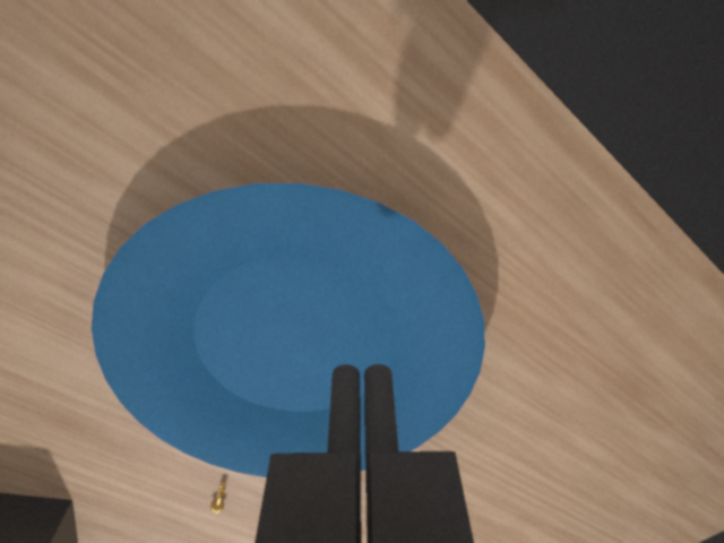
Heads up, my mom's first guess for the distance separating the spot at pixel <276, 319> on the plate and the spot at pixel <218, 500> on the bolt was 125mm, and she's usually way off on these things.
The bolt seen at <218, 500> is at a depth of 239mm.
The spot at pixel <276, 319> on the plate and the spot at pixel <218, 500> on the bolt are 124mm apart.
